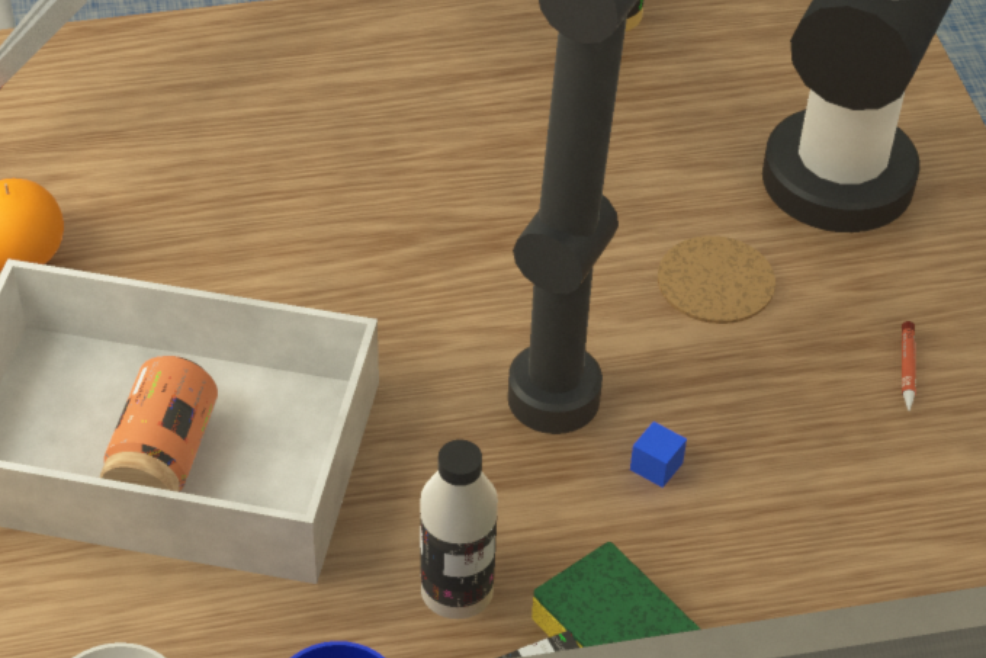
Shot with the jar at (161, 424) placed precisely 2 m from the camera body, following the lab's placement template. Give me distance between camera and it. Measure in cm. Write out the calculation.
Depth ≈ 200.0 cm, as given
There's nothing to calculate: the depth is 200.0 cm.
